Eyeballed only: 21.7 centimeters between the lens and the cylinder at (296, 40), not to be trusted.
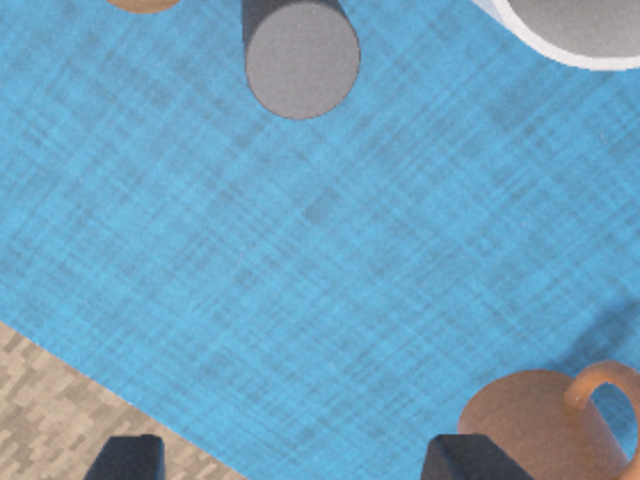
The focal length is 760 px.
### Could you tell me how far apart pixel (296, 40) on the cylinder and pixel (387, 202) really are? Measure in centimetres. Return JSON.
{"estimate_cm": 13.1}

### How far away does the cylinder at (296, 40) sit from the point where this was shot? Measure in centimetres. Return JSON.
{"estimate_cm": 23}

